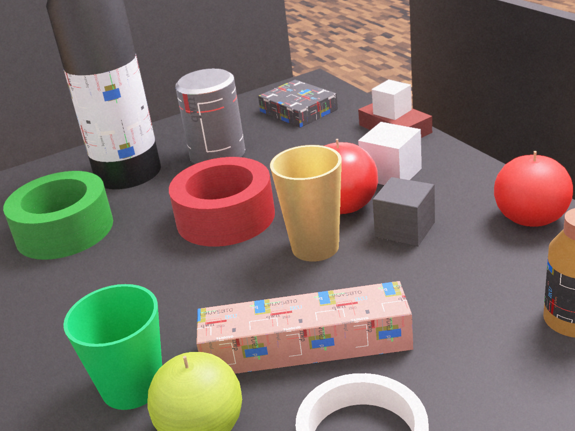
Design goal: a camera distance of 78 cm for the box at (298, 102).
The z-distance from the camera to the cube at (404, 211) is 72.9 cm.
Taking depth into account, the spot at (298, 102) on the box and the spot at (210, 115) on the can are 16.8 cm apart.
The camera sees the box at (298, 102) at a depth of 102.4 cm.
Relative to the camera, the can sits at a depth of 90.5 cm.
